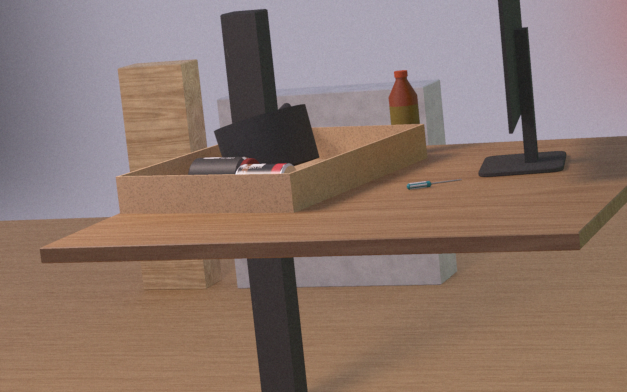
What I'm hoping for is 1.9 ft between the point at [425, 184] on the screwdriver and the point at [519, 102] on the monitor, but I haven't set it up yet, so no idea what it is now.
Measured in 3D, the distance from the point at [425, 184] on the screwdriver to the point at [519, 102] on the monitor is 0.9 ft.
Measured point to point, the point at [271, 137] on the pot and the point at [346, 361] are 7.5 ft apart.
